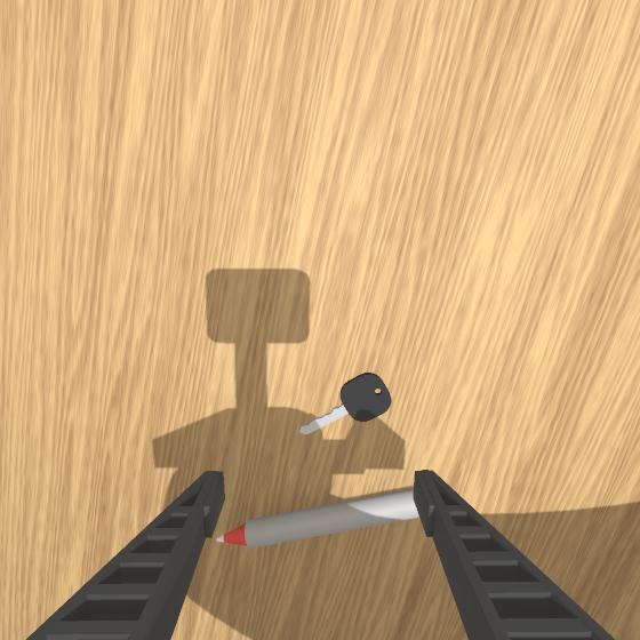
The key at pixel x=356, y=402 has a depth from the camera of 22 cm.
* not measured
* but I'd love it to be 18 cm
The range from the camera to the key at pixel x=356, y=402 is 22 cm.
